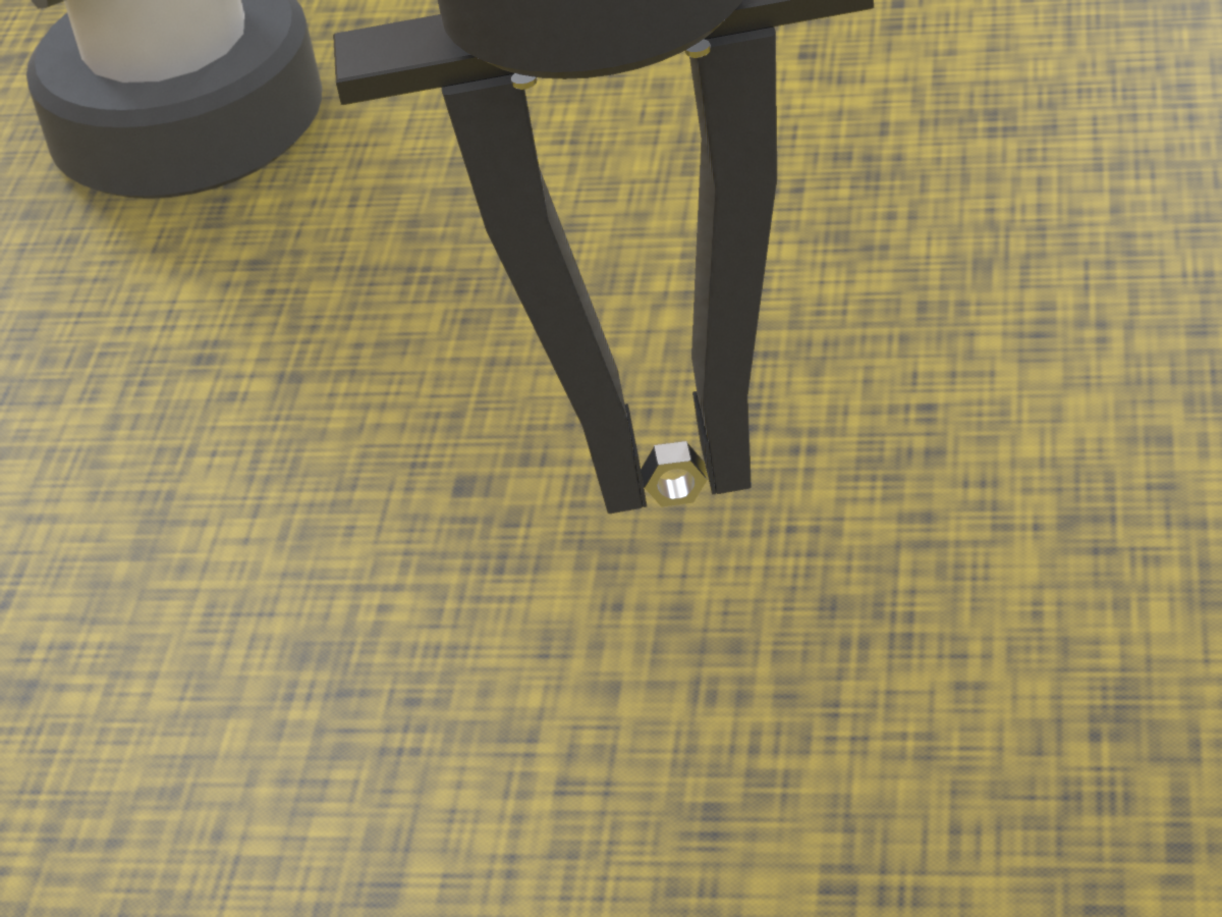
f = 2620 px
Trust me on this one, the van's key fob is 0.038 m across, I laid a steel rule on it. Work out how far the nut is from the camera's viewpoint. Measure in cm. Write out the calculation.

Physical size ≈ 1.4 cm
Edge pixels: (643, 478), (704, 470)
Size in the image = √((704 - 643)² + (478 - 470)²) = 62 px
Depth = focal length × physical size / size in the image = 2620 × 1.4 / 62 = 59.2 cm
